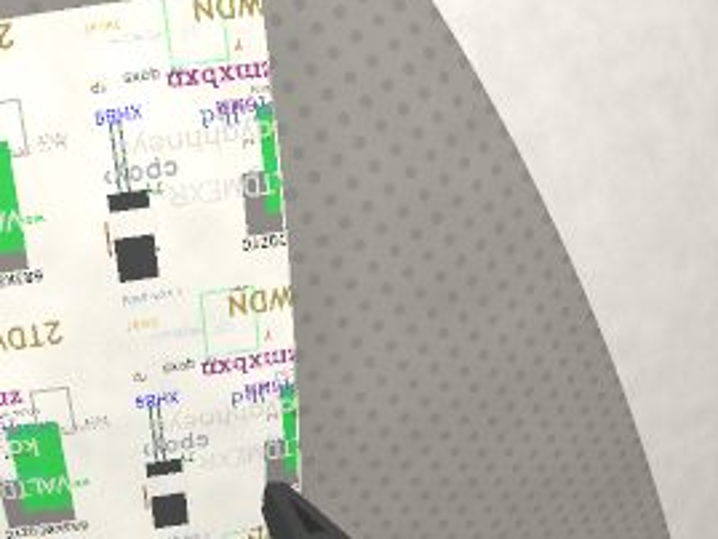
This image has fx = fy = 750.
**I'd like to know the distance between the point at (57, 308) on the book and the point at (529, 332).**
Around 188 mm, point to point.

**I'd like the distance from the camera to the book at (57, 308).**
198 mm, roughly.

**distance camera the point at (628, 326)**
1369 mm or so.

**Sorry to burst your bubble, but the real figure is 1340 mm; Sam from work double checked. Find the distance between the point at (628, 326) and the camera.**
The camera is 1340 mm from the point at (628, 326).

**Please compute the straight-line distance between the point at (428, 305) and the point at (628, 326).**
Straight line: 1173 mm.

